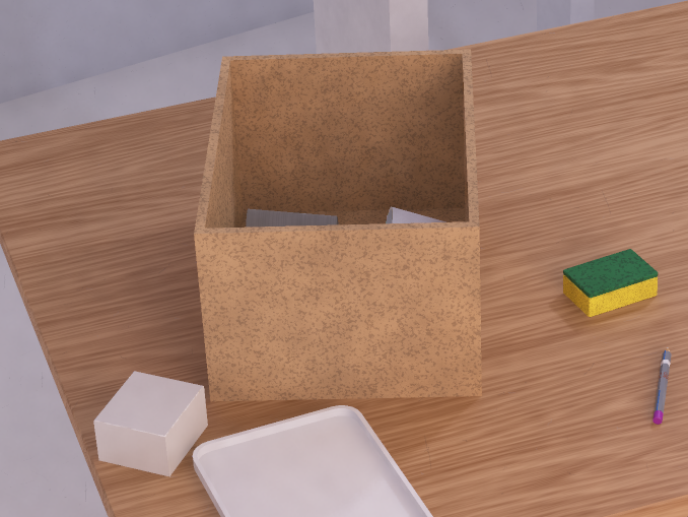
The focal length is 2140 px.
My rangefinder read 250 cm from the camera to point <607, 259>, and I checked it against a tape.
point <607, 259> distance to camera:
250 cm.
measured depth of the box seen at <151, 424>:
224 cm.
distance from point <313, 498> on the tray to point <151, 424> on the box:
19 cm.
